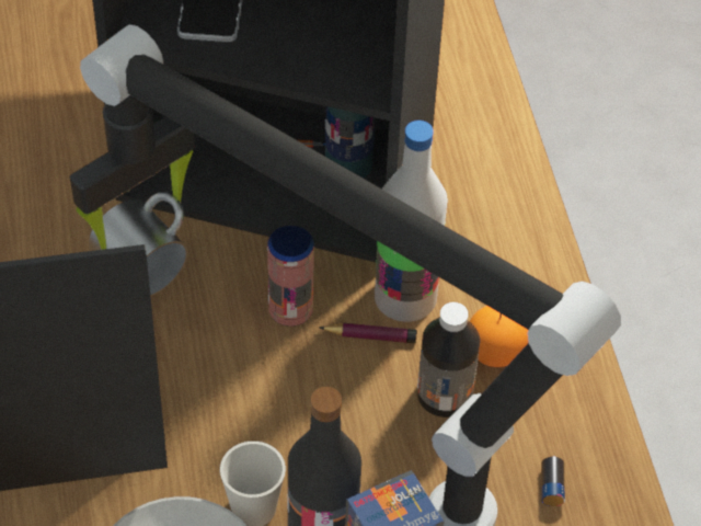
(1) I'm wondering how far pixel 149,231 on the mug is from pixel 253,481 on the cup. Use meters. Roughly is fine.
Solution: 0.3 metres
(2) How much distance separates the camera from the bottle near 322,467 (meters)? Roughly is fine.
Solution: 1.9 metres
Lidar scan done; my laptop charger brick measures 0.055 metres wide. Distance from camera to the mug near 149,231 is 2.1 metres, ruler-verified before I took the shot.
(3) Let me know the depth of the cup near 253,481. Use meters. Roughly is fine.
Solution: 2 metres
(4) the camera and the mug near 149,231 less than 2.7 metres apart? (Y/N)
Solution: Y
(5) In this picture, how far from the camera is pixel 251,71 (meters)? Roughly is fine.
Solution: 2.1 metres
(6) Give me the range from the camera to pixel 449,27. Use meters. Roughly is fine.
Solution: 2.5 metres
